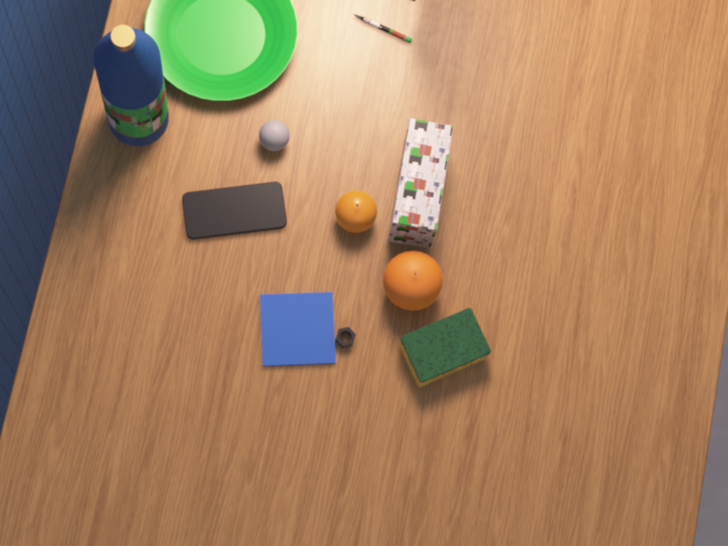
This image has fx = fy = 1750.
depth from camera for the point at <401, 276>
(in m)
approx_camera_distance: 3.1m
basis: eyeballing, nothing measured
Measured from the camera, the point at <401, 276> is 2.4m away.
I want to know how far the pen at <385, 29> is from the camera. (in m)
Along the camera's viewing axis, the pen at <385, 29> is 2.6m out.
